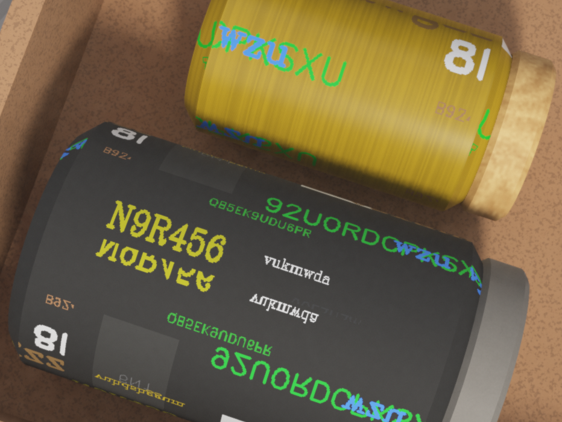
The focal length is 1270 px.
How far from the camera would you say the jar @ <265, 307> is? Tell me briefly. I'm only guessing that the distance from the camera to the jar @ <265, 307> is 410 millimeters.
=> The camera is 367 millimeters from the jar @ <265, 307>.
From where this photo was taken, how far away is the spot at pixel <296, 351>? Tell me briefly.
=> Looks like 367 millimeters.
